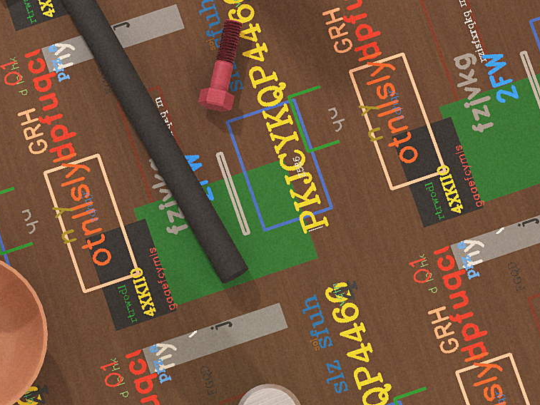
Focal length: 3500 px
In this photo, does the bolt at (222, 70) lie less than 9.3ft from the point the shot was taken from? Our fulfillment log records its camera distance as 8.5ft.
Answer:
yep
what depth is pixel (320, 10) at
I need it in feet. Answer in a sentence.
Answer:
The distance from the camera to pixel (320, 10) is 8.6ft.
